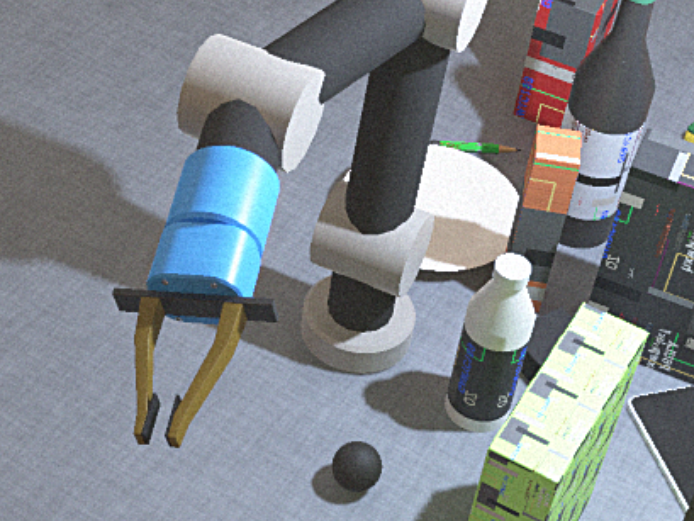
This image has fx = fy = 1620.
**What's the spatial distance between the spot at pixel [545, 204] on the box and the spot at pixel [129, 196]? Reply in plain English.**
The segment joining the spot at pixel [545, 204] on the box and the spot at pixel [129, 196] has a length of 0.42 m.

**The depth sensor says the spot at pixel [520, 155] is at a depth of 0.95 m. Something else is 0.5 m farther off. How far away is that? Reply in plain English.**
It works out to 1.45 m.

